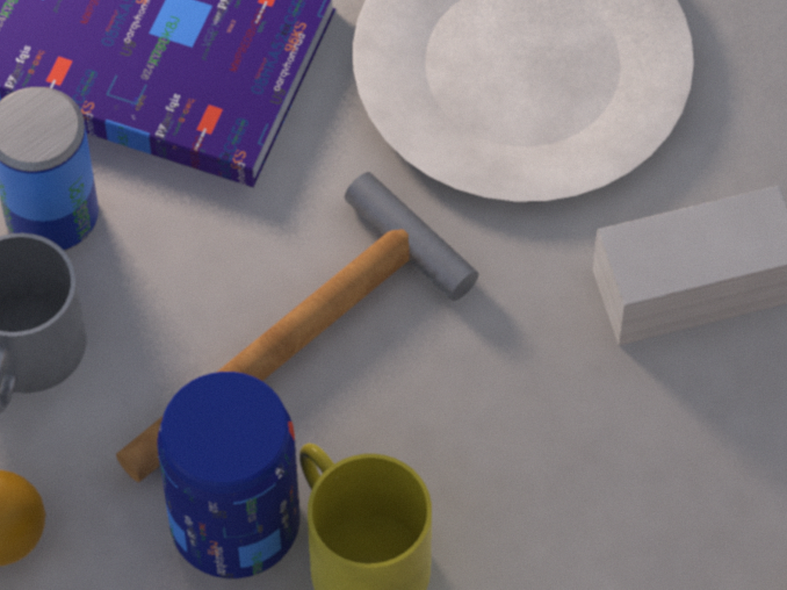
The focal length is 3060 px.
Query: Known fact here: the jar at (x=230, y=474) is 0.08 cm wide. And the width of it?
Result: Roughly 0.08 meters. The 0.08 cm figure must have the wrong number or unit.
